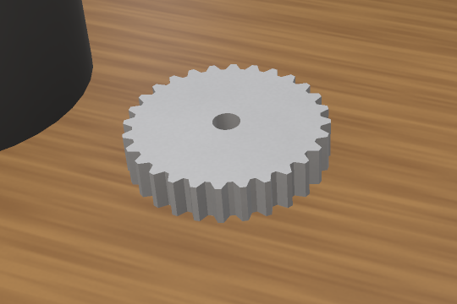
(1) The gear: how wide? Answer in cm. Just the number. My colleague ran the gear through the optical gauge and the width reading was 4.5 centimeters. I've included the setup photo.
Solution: 4.5
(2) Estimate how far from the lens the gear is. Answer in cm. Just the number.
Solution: 21.1
